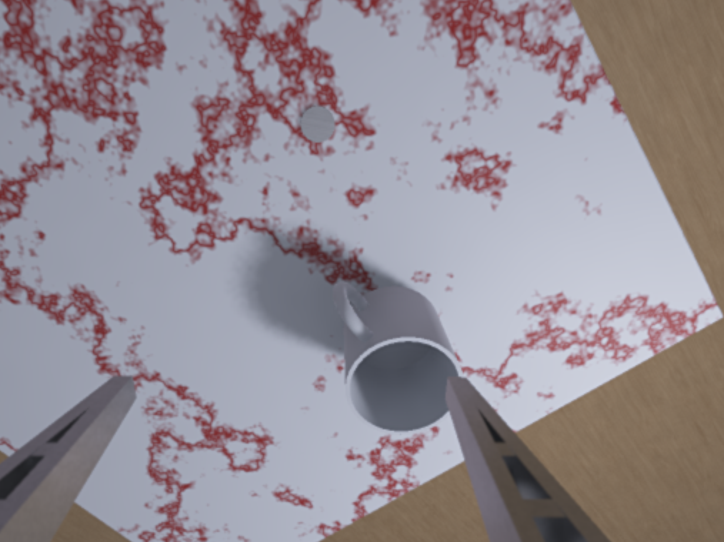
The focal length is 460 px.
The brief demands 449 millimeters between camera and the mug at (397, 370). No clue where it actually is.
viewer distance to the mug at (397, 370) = 412 millimeters.
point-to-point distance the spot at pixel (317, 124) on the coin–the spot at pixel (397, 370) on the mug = 220 millimeters.
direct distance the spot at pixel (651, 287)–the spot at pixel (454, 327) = 169 millimeters.
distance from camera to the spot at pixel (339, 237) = 368 millimeters.
